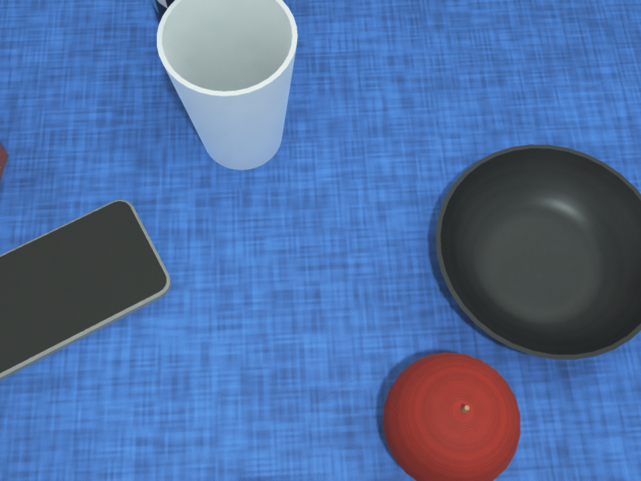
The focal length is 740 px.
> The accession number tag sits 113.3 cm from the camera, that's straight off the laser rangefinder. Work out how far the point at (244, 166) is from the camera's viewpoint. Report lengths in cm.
52.1
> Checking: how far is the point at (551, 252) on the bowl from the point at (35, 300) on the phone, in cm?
34.6
